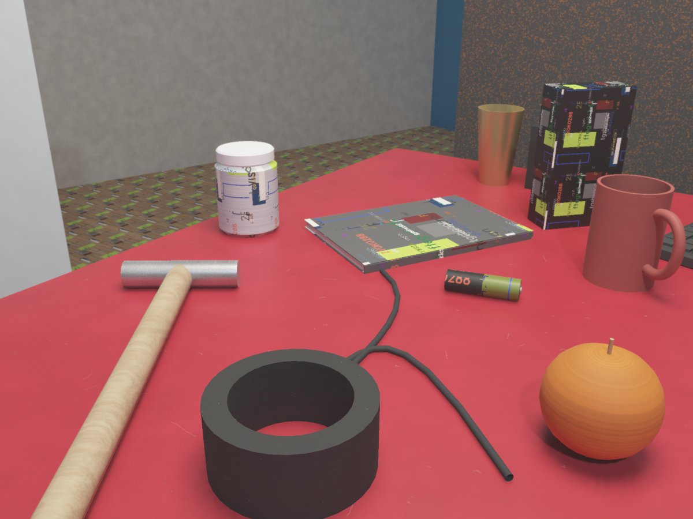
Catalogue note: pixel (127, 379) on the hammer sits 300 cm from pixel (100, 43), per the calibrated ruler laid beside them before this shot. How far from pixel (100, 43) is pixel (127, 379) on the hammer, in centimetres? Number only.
300

